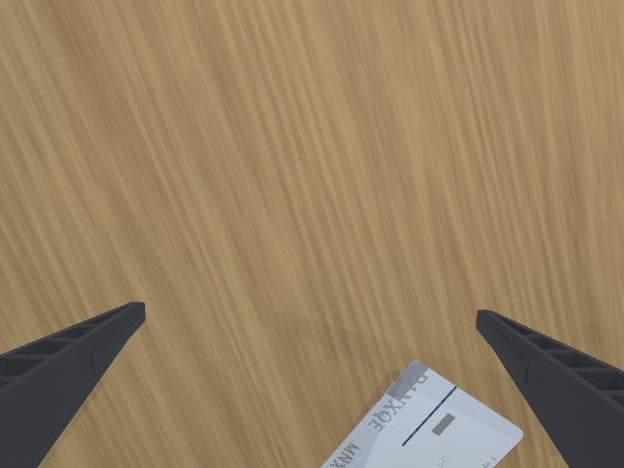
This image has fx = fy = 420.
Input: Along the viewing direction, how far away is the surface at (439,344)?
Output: The surface at (439,344) is at a depth of 153 millimetres.
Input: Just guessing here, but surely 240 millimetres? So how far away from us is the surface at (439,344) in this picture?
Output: Along the camera's viewing axis, the surface at (439,344) is 153 millimetres out.
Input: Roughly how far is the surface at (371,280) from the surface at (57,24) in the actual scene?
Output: From the surface at (371,280) to the surface at (57,24) it is 127 millimetres.
